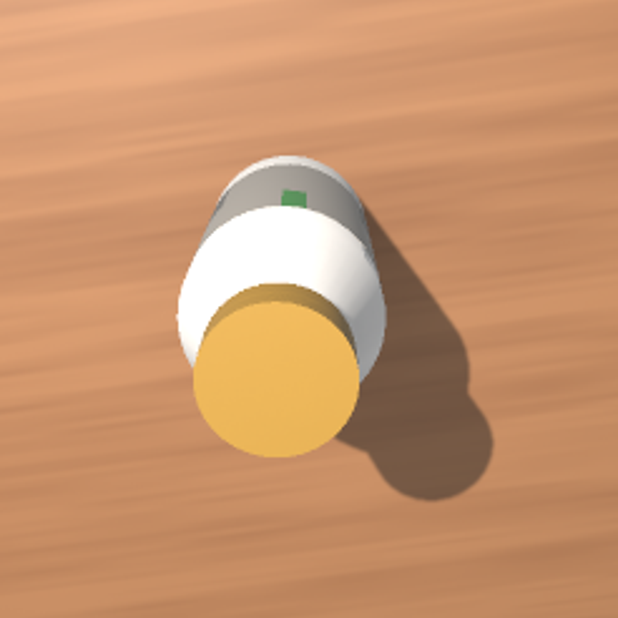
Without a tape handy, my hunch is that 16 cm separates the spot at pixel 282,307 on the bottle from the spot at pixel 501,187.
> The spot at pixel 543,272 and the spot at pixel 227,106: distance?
about 10 cm
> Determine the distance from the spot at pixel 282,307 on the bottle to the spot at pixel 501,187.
about 13 cm
